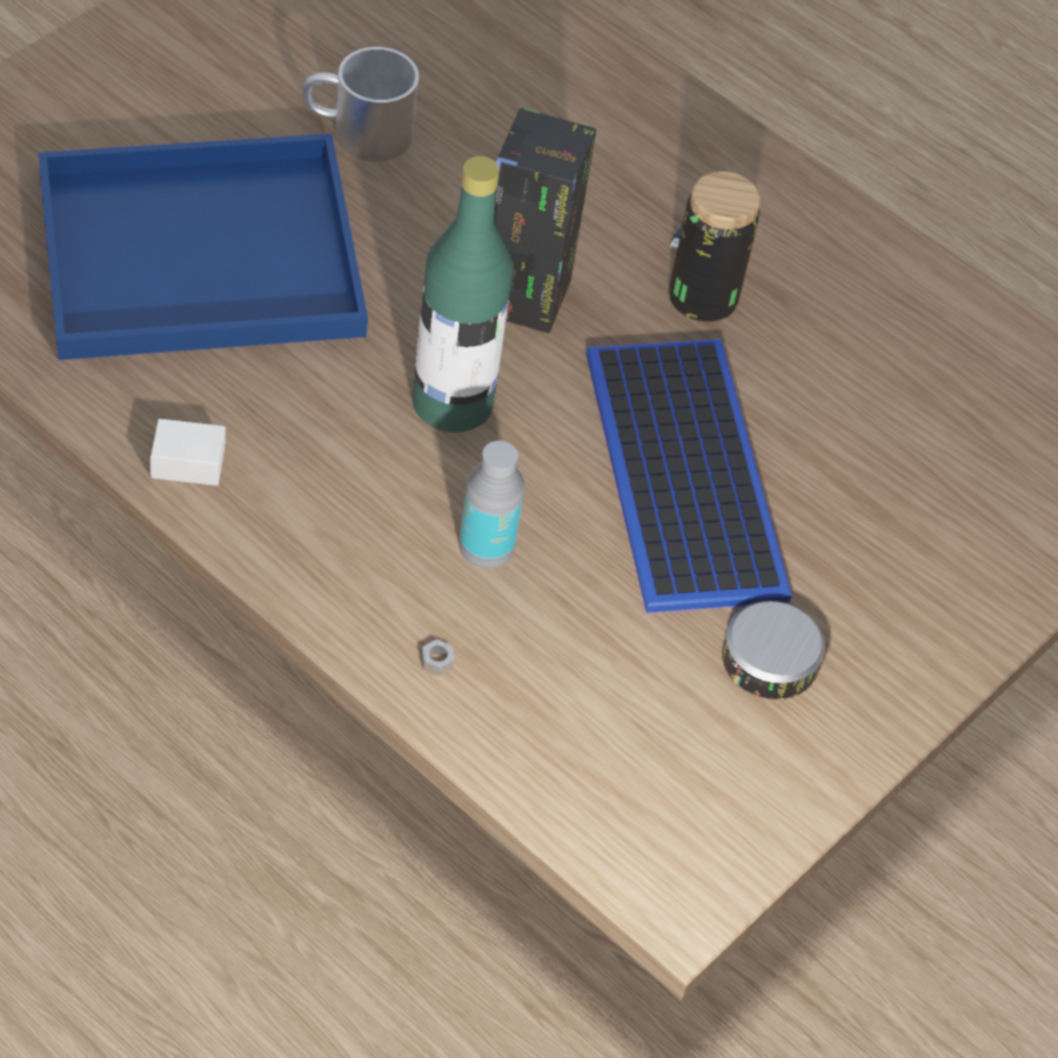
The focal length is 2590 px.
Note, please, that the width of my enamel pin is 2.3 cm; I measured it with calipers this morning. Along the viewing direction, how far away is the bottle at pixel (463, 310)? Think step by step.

Actual size ≈ 7.4 cm
Endpoints: (424, 290), (508, 298)
Apparent size = √((508 - 424)² + (298 - 290)²) = 84 px
Distance from the camera = focal length · actual size / apparent size = 2590 · 7.4 / 84 = 228.2 cm
